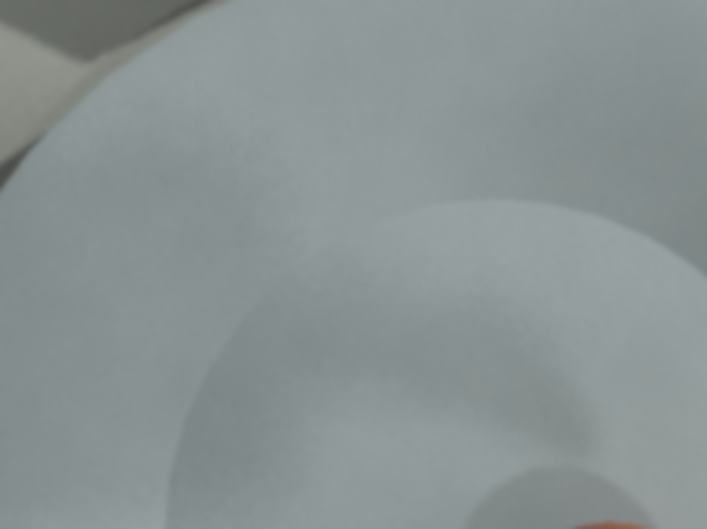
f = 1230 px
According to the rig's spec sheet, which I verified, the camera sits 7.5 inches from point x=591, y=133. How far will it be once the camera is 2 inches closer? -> 5.5 inches
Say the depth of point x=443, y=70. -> Approx. 7.4 inches
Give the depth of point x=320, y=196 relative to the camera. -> Approx. 7.5 inches
